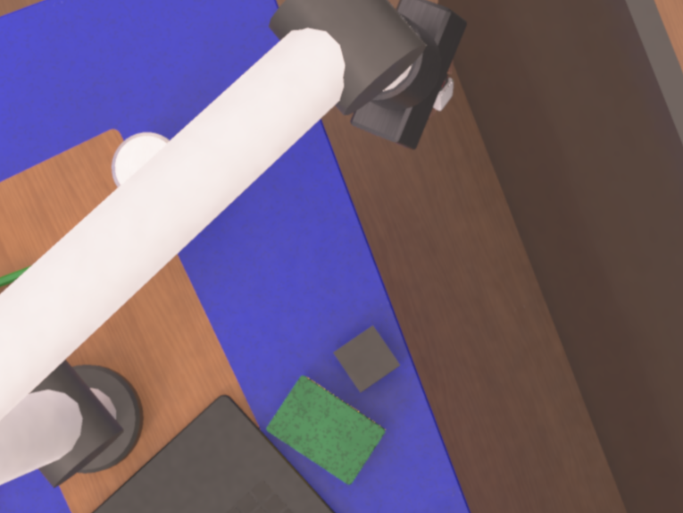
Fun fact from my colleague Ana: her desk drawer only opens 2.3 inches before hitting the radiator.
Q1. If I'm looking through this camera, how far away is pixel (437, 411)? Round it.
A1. 106 inches

